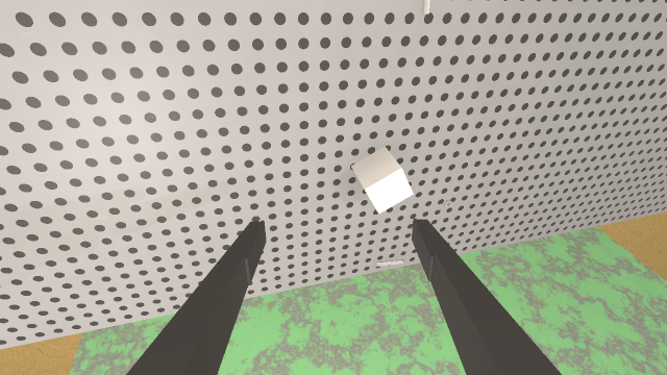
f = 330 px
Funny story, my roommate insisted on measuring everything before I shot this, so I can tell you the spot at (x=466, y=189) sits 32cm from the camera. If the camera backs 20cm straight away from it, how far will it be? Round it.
52cm
